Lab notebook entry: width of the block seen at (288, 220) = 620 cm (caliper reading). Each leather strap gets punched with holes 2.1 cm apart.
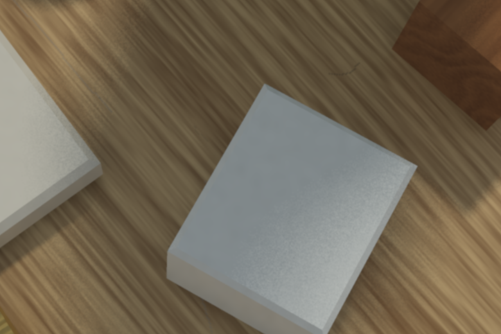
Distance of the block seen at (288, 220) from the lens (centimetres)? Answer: That's 24 cm.
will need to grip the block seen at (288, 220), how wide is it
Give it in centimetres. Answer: That 620 cm doesn't fit this picture. I'd estimate 3.7 cm.
